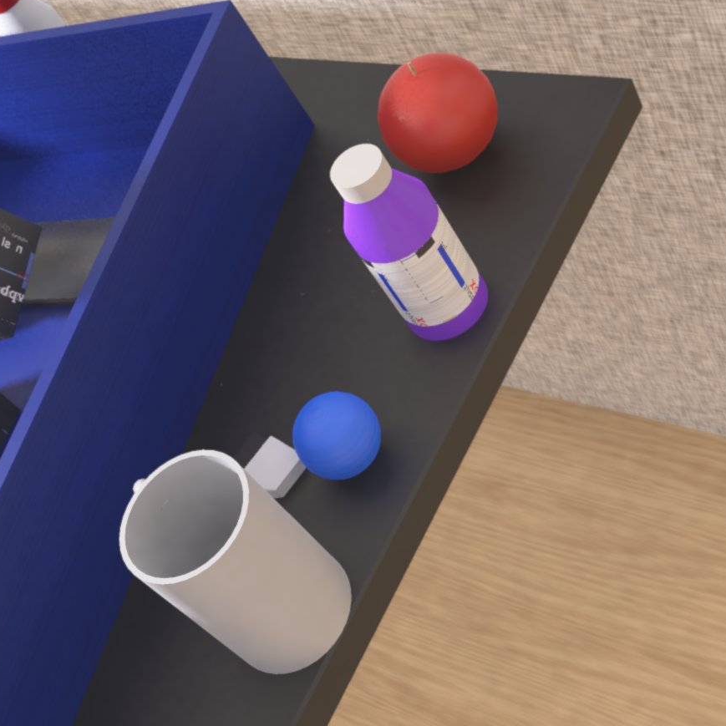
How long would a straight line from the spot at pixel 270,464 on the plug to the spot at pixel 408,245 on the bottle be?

153 mm

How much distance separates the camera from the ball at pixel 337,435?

709 mm

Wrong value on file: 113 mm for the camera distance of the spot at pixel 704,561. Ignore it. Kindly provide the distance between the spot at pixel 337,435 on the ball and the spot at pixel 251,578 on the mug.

111 mm

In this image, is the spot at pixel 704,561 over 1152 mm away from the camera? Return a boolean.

true

